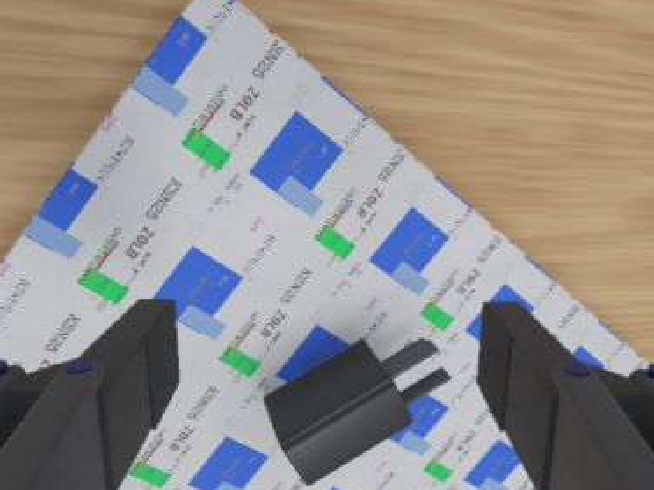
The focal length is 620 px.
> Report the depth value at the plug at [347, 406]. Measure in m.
About 0.189 metres.
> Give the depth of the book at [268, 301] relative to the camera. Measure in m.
About 0.2 metres.
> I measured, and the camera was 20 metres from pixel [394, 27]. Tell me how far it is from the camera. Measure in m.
It looks closer to 0.191 metres, so I'd double-check that 20 metres.
